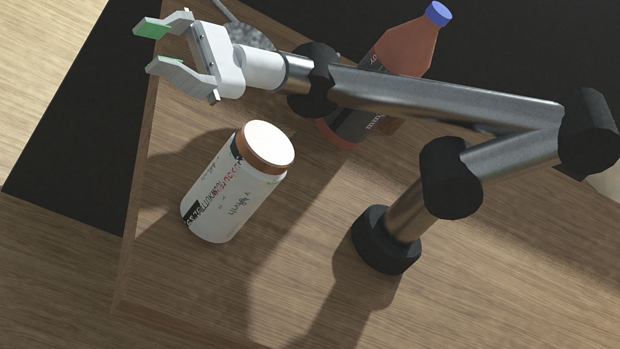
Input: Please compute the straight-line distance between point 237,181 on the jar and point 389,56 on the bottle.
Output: 31.6 cm.
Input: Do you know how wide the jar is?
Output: 6.2 cm.
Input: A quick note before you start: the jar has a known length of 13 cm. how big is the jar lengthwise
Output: 13 cm.
